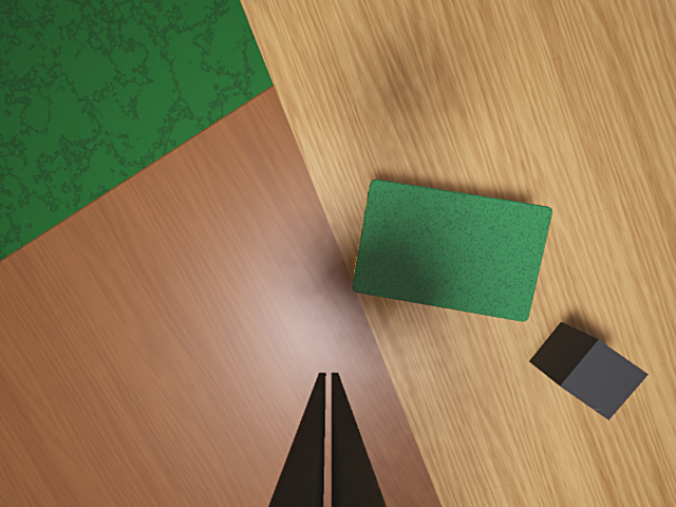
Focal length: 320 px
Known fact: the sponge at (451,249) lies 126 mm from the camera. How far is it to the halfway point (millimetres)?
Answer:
63 mm
